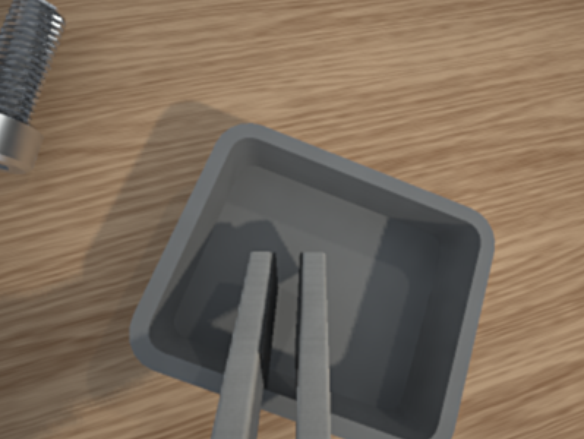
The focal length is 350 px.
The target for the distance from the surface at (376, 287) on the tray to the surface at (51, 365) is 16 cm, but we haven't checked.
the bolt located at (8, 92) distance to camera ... 15 cm
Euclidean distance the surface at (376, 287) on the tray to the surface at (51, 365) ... 14 cm
